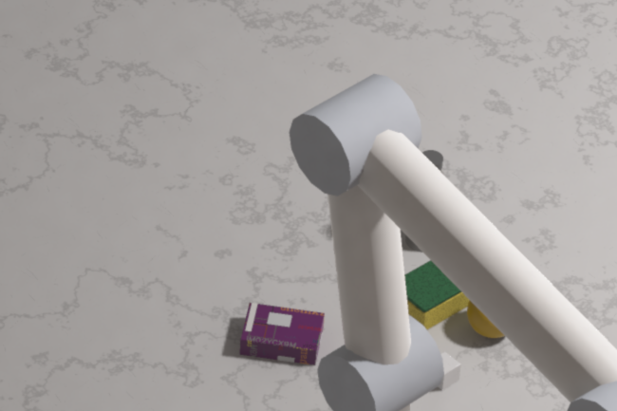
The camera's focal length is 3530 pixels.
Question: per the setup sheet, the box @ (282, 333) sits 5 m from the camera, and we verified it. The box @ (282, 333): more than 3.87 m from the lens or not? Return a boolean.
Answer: True

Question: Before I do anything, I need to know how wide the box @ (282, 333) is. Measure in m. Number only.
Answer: 0.11

